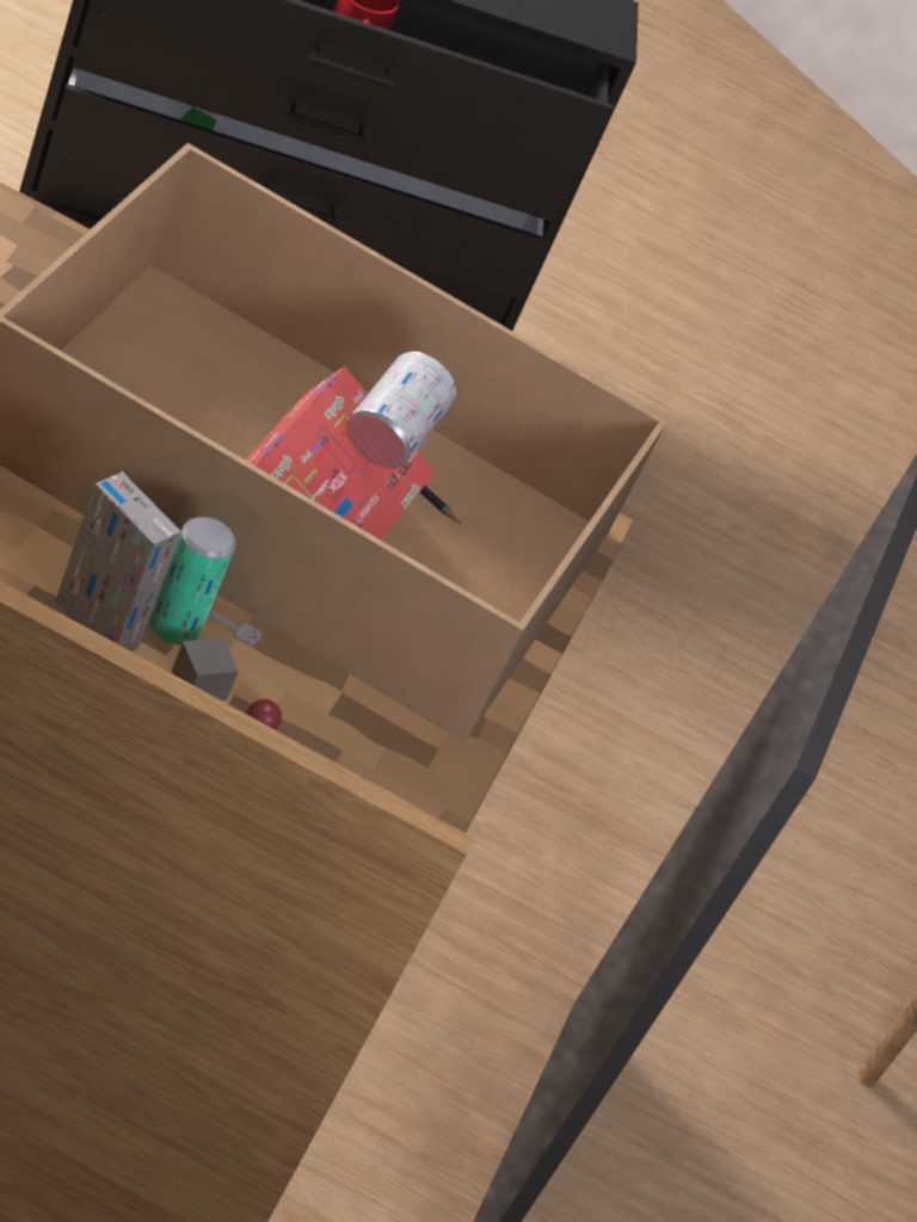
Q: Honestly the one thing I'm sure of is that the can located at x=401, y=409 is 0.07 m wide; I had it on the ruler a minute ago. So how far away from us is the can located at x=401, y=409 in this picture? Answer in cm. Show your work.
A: Physical span = 7.0 cm (your figure)
Endpoints: (374, 388), (429, 432)
Apparent span = √((429 − 374)² + (432 − 388)²) = 70 px
Focal length ≈ 2720 px
Distance = focal length × physical span / apparent span = 2720 × 7.0 / 70 = 272.0 cm
